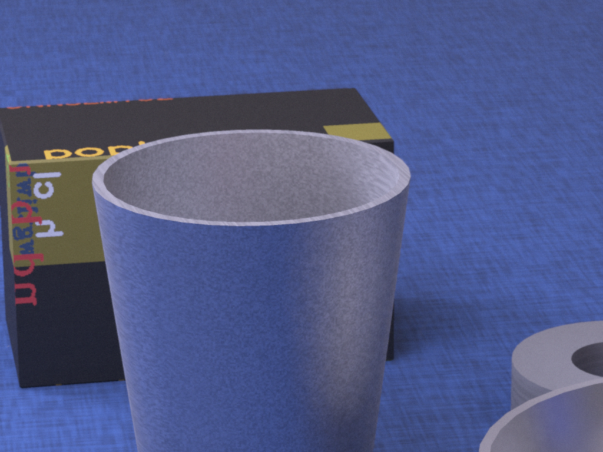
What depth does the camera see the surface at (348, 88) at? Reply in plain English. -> The depth is 90 centimetres.
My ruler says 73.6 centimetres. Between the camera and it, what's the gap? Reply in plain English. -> According to the information above, 73.6 centimetres.
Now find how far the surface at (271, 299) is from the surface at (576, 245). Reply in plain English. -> I get 25 centimetres.
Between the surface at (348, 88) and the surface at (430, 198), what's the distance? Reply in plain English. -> I get 11.3 centimetres.
